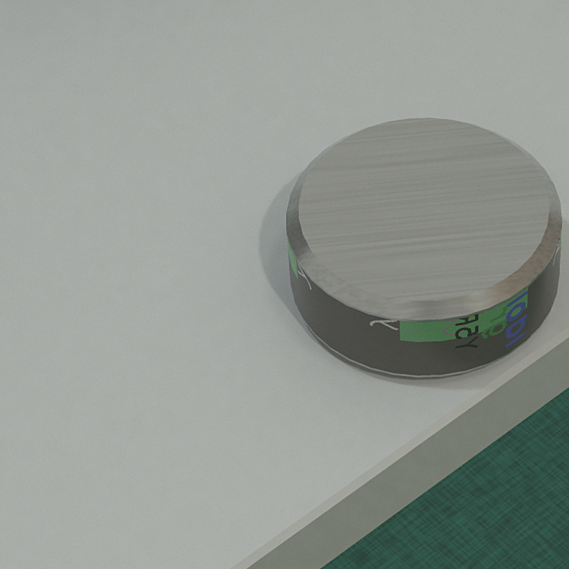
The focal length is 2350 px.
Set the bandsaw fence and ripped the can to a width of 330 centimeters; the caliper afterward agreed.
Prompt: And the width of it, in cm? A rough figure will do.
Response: That 330 centimeters doesn't fit this picture. I'd estimate 8 centimeters.

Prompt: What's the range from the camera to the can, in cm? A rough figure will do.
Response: Estimated at 71 centimeters.

